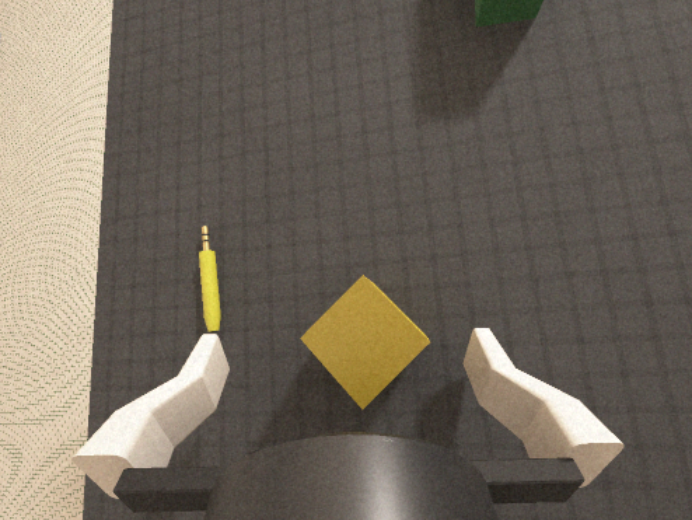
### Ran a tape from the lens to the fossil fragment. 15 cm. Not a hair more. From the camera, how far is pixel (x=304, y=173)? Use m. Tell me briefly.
I'd estimate 0.166 m.

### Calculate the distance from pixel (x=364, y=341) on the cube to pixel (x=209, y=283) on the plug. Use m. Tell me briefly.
Around 0.089 m, point to point.

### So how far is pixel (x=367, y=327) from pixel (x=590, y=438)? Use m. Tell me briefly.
I get 0.068 m.

